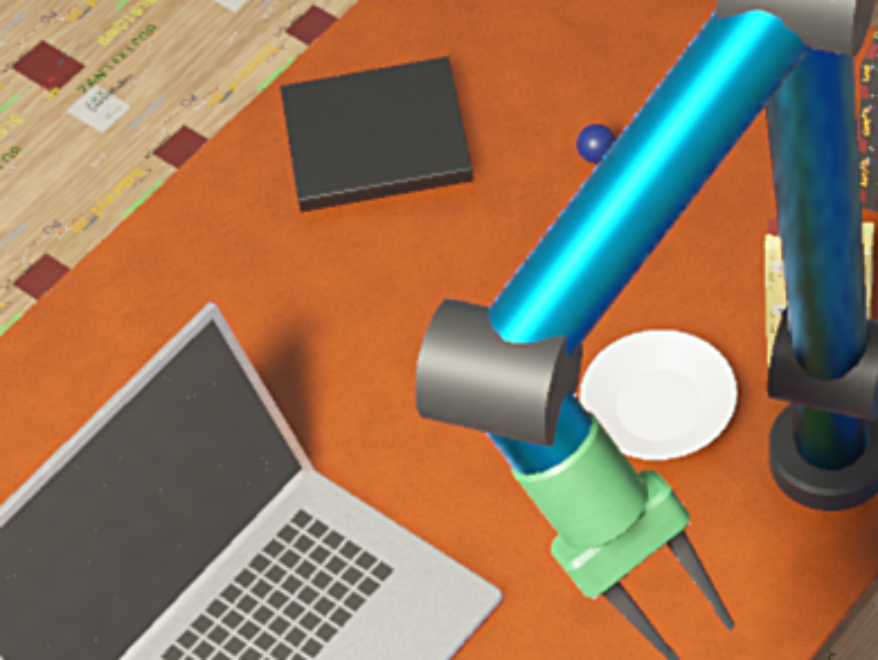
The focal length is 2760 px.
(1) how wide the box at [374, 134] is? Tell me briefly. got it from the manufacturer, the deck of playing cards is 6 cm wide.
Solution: 17 cm
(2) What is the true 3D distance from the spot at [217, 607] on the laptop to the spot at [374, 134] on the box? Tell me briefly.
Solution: The distance is about 54 cm.
